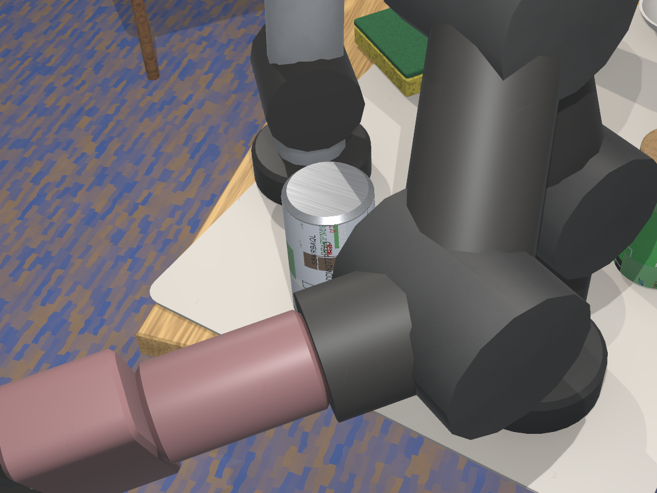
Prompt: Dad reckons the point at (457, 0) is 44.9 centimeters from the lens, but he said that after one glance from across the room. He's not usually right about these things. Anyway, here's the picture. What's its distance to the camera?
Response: Its depth is about 42.7 centimeters.

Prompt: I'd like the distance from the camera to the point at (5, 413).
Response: 38.5 centimeters from the camera.

